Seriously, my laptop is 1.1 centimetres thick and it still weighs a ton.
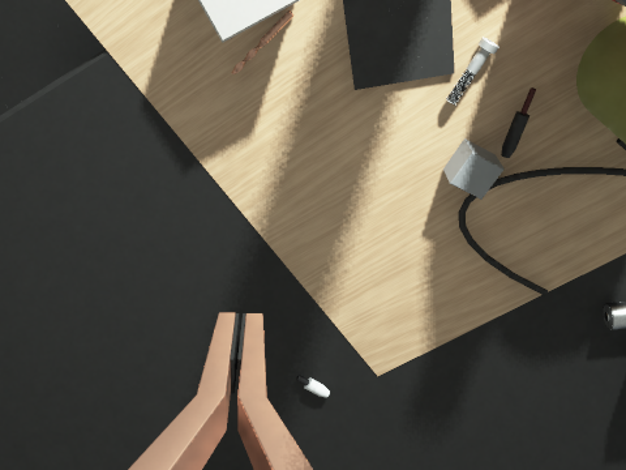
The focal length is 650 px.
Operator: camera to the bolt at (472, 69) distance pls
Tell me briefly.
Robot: I'd say 42.5 centimetres.
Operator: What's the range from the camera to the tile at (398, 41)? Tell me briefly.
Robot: Roughly 42.1 centimetres from the viewpoint.
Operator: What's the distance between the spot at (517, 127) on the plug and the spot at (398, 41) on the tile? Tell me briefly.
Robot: Around 10 centimetres.
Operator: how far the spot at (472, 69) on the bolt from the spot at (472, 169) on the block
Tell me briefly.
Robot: Estimated: 6.5 centimetres.
